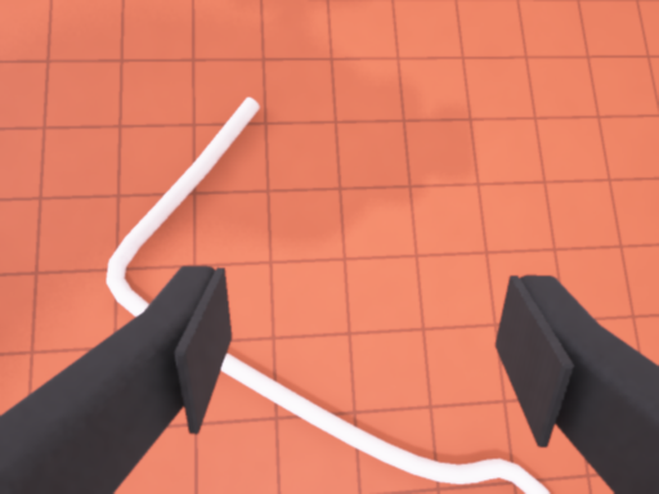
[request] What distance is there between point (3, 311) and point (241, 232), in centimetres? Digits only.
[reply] 10.2
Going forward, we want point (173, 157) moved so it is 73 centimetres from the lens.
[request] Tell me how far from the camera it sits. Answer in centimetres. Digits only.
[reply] 21.3
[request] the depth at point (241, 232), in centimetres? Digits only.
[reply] 20.9
